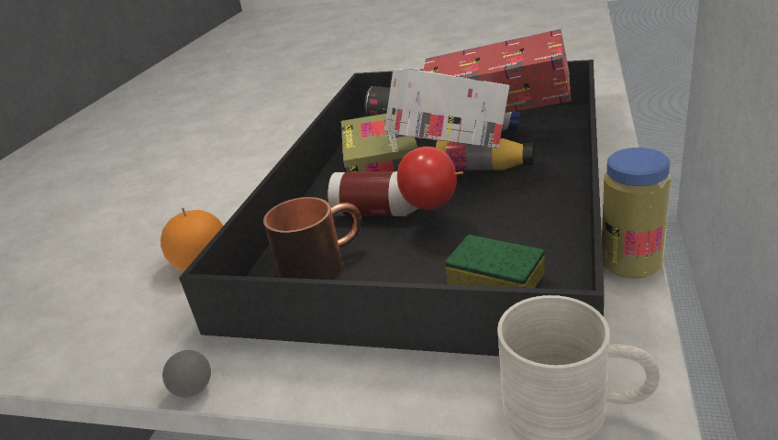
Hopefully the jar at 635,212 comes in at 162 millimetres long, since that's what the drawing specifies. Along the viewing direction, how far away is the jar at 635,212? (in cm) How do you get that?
Real size ≈ 13.0 cm
Opposite edges: (633, 278), (638, 148)
Size in the image = √((638 - 633)² + (278 - 148)²) = 130 px
Focal length ≈ 640 px
Depth = focal length · real size / size in the image = 640 · 13.0 / 130 = 64.0 cm
